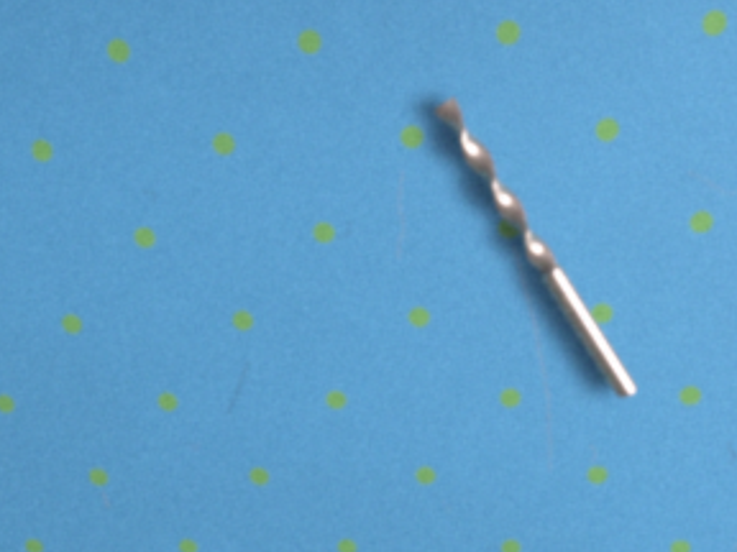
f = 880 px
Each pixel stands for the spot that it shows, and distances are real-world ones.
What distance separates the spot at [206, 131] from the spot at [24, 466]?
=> 6.3 cm
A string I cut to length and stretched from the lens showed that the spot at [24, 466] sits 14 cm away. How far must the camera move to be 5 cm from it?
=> 9 cm
